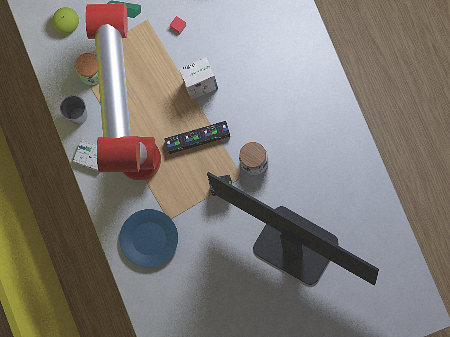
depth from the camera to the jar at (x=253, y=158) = 481 centimetres
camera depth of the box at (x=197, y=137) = 490 centimetres
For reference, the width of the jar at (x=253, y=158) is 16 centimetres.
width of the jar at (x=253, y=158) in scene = 16 centimetres
